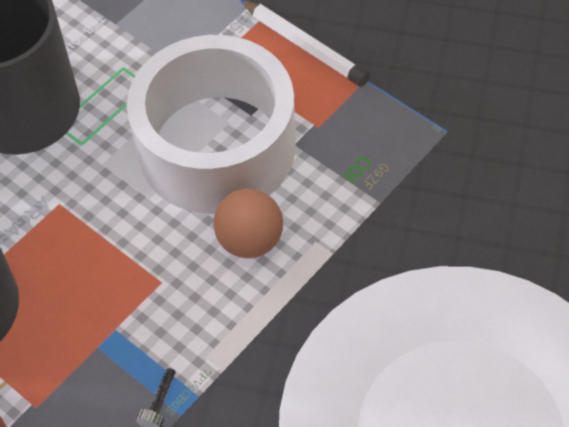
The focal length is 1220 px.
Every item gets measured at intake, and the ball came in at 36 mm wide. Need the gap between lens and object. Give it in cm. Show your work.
Physical size: about 3.6 cm (given)
Edges: (224, 248), (272, 199)
Size in pixels = sqrt((272 - 224)^2 + (248 - 199)^2) = 69 px
Distance from the camera = focal length * physical size / size in pixels = 1220 * 3.6 / 69 = 63.7 cm
